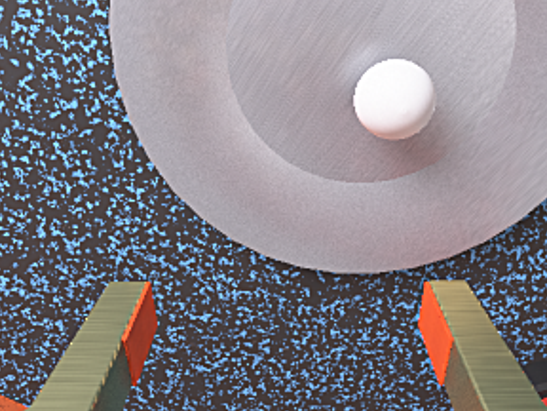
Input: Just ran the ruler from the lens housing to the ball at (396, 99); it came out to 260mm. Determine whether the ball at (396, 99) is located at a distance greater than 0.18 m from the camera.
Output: Yes
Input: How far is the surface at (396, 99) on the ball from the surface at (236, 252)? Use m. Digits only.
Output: 0.197
